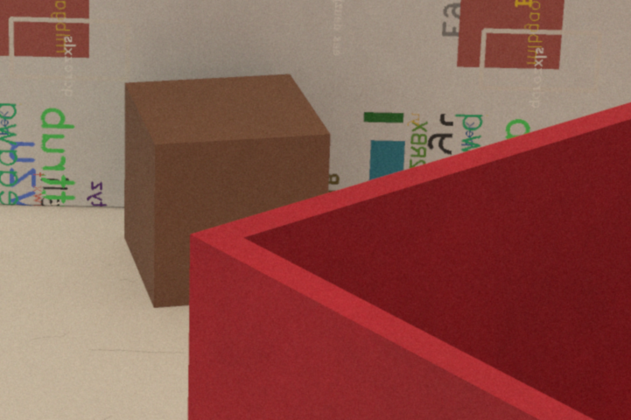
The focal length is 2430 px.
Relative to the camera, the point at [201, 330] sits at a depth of 34.5 cm.
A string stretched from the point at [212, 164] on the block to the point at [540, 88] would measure 10.3 cm.
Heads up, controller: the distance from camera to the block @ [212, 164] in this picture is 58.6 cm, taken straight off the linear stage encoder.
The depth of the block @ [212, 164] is 58.6 cm.
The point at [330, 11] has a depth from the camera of 63.2 cm.
